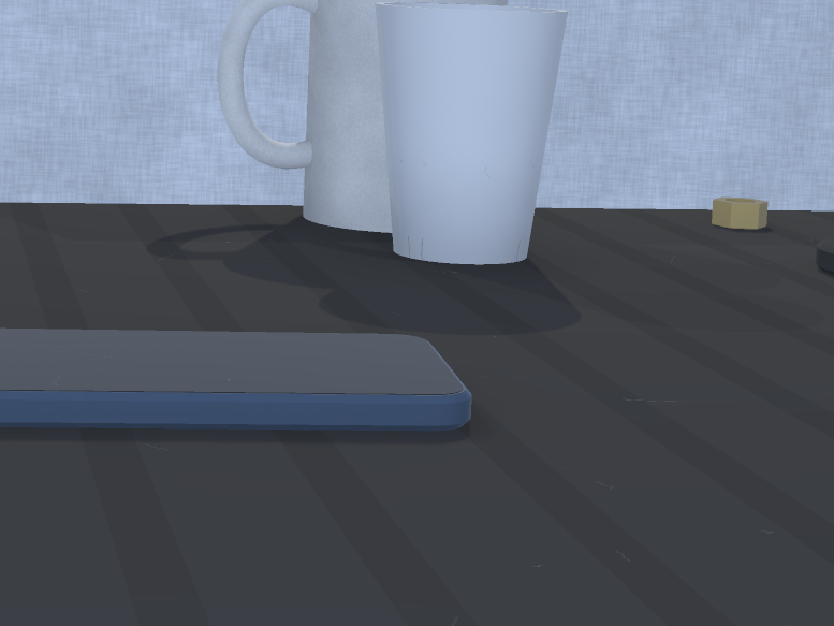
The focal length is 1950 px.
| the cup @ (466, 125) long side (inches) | 3.5 |
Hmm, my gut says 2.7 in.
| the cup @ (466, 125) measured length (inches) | 3.5 |
